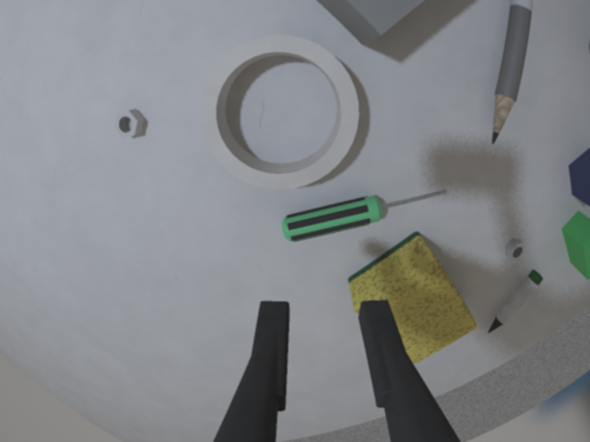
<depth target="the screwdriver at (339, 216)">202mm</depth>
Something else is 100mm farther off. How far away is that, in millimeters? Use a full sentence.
Going by the figure you gave, it's 302mm.
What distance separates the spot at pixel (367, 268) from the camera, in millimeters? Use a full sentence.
The spot at pixel (367, 268) is at a depth of 240mm.
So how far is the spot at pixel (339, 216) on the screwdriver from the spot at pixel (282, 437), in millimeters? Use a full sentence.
A string stretched from the spot at pixel (339, 216) on the screwdriver to the spot at pixel (282, 437) would measure 465mm.
